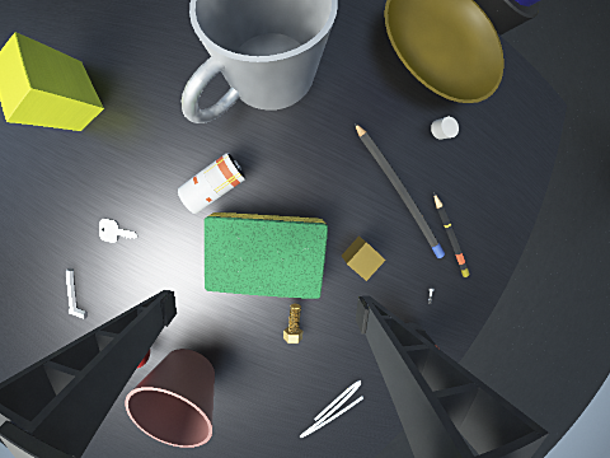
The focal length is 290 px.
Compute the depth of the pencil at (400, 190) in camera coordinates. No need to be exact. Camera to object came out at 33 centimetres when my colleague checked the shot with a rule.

33 centimetres.

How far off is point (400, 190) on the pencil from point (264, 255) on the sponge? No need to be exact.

18 centimetres.

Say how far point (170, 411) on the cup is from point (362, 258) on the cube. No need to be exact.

34 centimetres.

